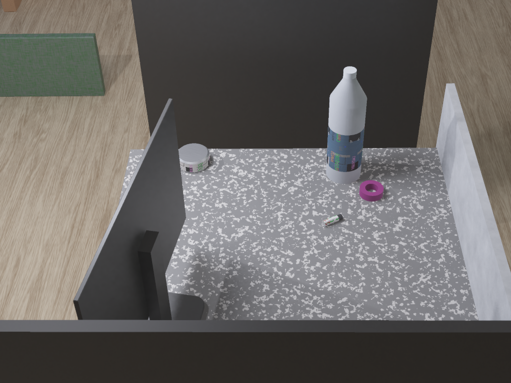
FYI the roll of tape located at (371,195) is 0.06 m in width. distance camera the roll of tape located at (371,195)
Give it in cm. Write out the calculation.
True span ≈ 6.0 cm, as given
Endpoints: (359, 190), (383, 190)
Span in pixels = 383 - 359 = 24 px
Focal length ≈ 790 px
Distance = focal length × true span / span in pixels = 790 × 6.0 / 24 = 197.5 cm
